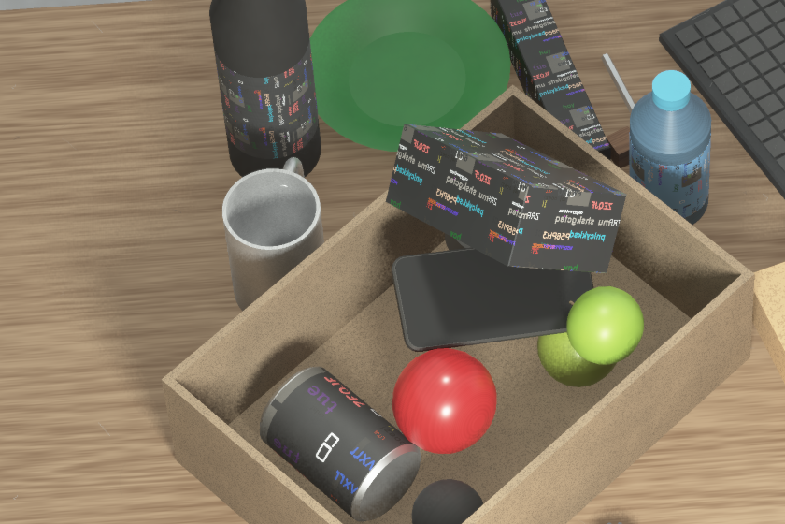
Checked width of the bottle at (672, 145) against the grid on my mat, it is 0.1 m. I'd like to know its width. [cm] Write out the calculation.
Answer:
Physical span ~ 10.0 cm (as stated)
So the width is 10.0 cm.
